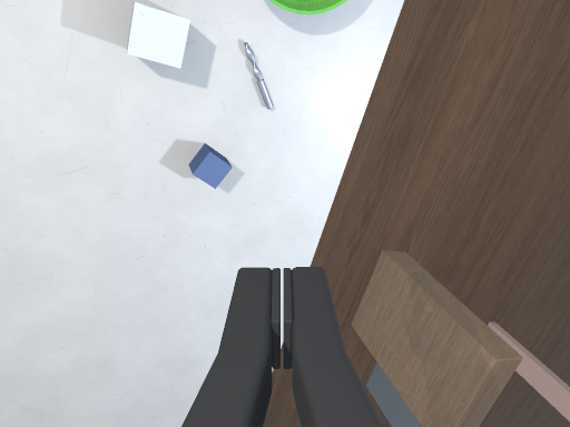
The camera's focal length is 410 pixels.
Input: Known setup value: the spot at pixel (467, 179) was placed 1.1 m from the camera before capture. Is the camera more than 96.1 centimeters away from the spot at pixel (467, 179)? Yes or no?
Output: yes
